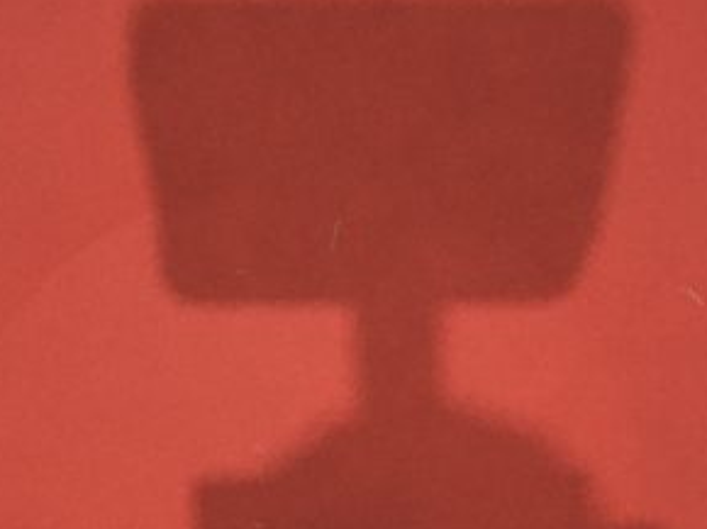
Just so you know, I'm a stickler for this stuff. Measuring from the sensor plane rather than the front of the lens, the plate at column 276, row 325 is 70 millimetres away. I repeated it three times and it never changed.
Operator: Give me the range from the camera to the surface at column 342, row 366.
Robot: 71 millimetres
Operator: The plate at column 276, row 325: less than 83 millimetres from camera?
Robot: yes
